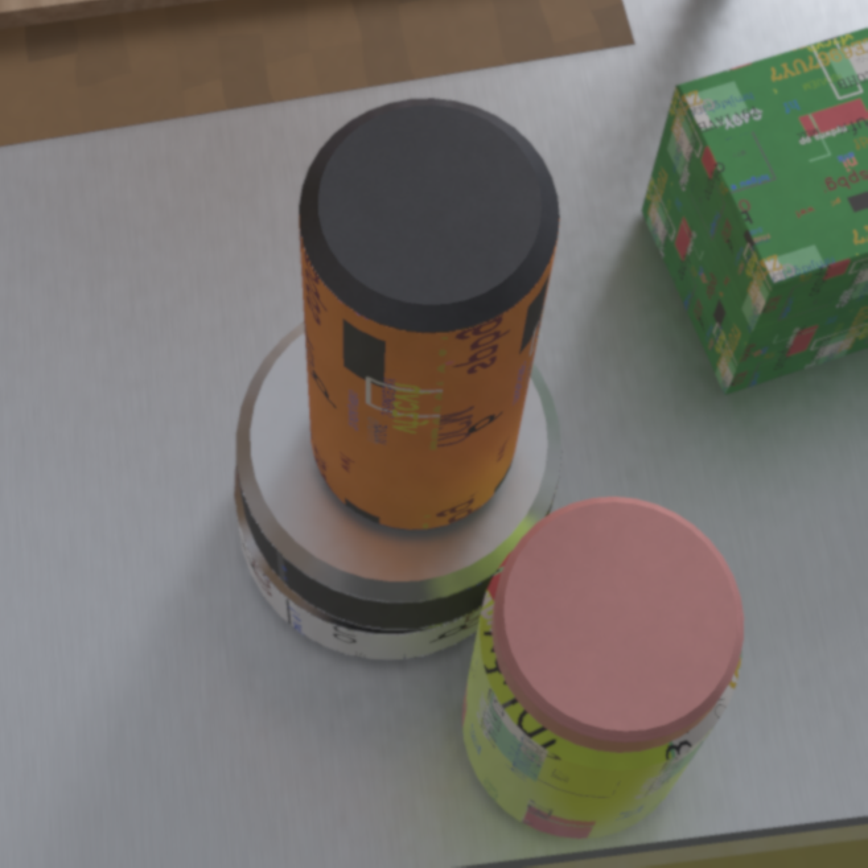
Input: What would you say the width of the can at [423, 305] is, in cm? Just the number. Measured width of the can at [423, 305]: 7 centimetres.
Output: 7
